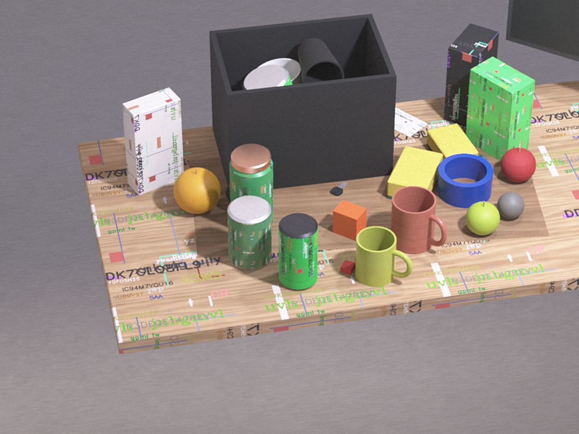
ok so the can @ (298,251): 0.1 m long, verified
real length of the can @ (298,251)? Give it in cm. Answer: 10
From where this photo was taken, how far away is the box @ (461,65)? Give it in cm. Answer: 268
